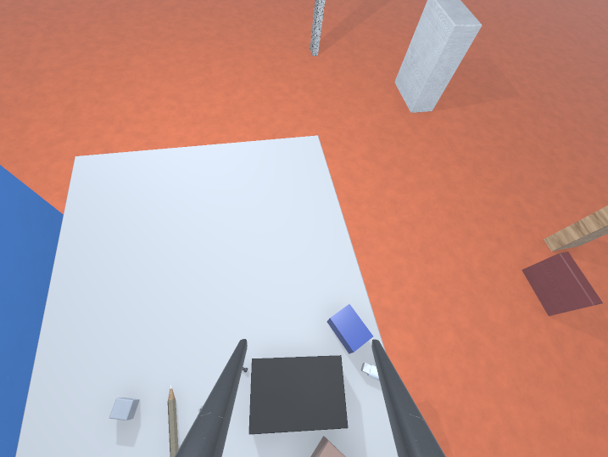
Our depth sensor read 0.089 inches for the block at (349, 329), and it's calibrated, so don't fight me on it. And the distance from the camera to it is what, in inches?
About 17.4 inches, going by the photo. Is 0.089 inches a typo?
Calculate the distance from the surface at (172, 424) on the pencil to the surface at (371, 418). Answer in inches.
10.9 inches
